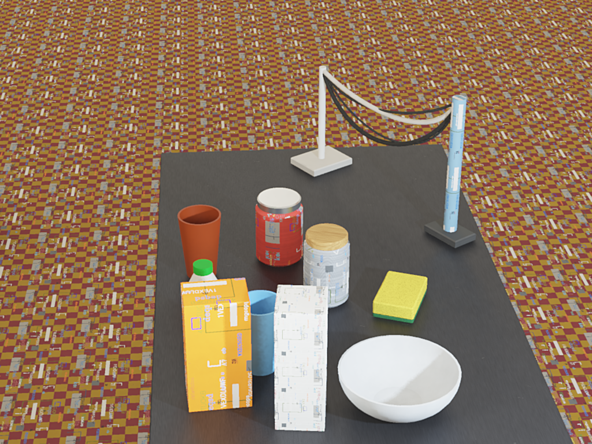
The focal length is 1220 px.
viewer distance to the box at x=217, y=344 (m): 1.71
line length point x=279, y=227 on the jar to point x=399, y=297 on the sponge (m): 0.25
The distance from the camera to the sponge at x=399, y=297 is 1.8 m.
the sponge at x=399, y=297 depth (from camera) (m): 1.8
